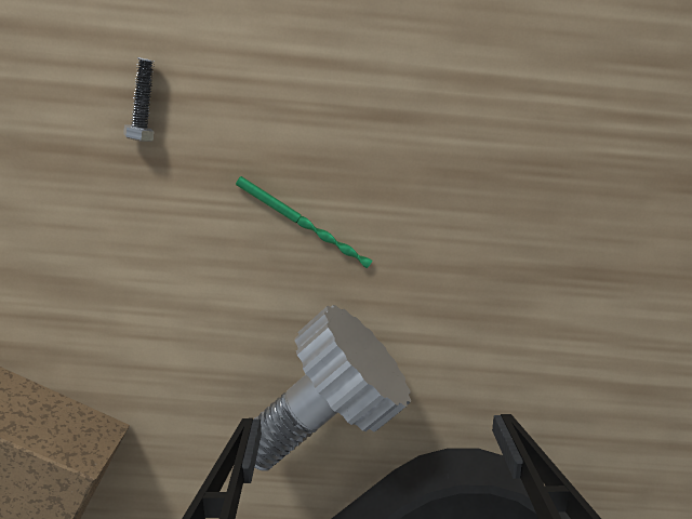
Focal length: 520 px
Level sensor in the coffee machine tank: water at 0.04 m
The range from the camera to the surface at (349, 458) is 0.241 m.
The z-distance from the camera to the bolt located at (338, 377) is 0.176 m.
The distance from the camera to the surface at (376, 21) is 0.183 m.
